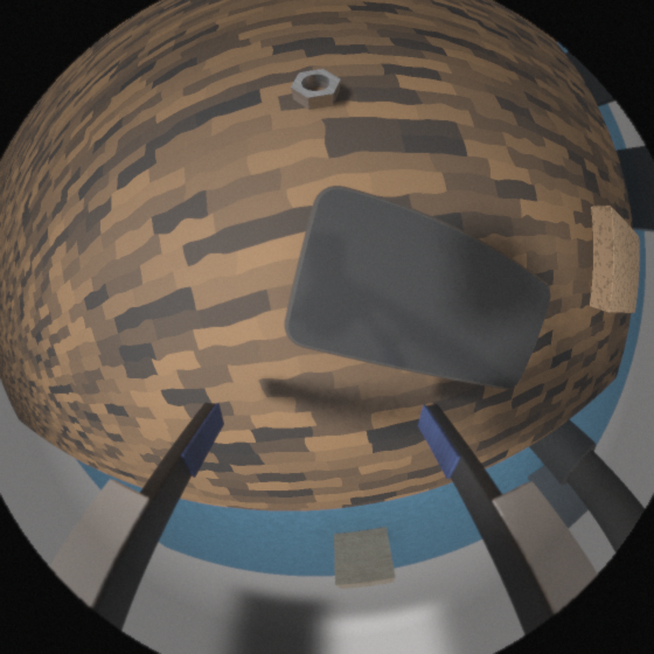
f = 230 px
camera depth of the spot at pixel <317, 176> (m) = 0.081
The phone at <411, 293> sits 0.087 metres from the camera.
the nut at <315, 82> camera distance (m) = 0.062
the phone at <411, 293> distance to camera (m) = 0.087
